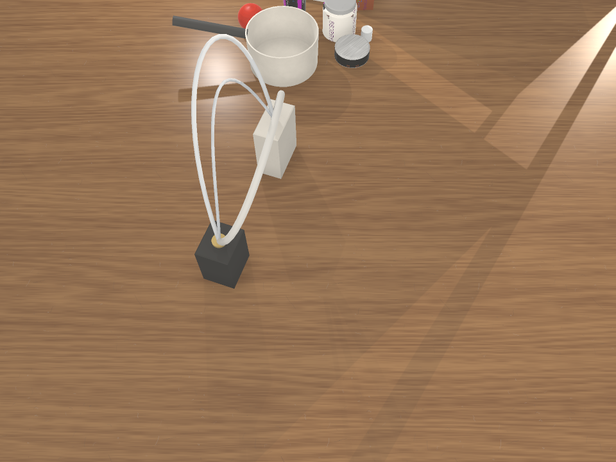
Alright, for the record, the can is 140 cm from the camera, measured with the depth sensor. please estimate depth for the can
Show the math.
Depth = 140.0 cm (as stated)
So the depth is 140.0 cm.
